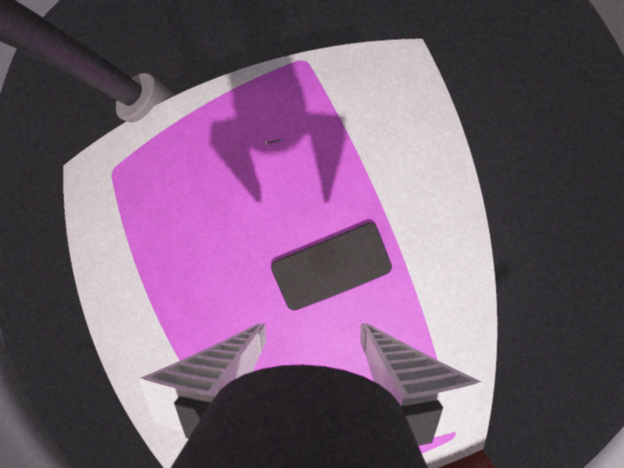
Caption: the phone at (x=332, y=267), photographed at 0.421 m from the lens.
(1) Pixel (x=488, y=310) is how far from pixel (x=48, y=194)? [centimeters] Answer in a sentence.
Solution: As the crow flies, pixel (x=48, y=194) to pixel (x=488, y=310) is 333.8 centimeters.
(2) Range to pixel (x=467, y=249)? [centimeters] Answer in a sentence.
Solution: Pixel (x=467, y=249) has a depth from the camera of 41.7 centimeters.
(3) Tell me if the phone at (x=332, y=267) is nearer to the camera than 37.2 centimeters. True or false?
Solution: false
